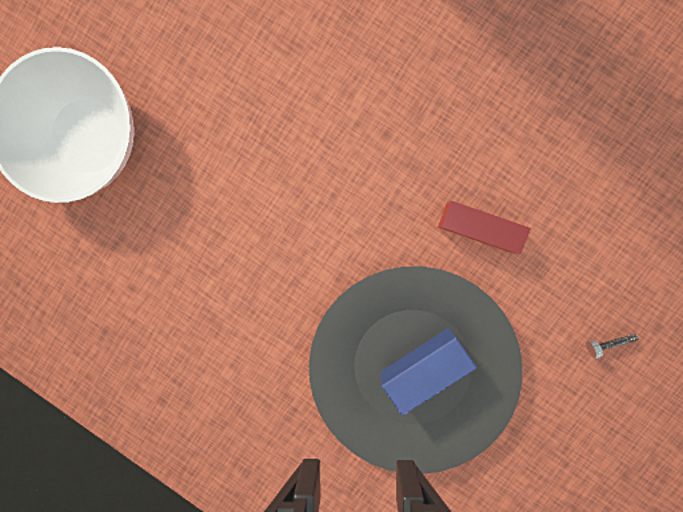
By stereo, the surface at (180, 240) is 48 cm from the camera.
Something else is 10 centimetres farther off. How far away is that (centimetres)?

58 centimetres

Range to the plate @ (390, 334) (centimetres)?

about 46.2 centimetres

